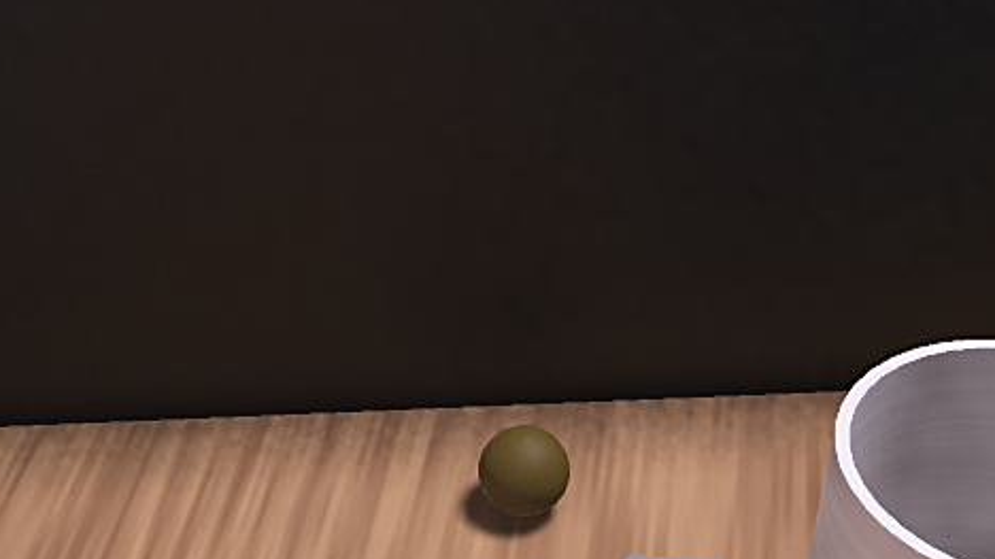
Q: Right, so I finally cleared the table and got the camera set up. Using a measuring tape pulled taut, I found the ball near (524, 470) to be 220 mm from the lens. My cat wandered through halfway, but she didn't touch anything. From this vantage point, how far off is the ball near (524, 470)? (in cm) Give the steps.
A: Distance = 22.0 cm (your figure)
There's nothing to calculate: the depth is 22.0 cm.
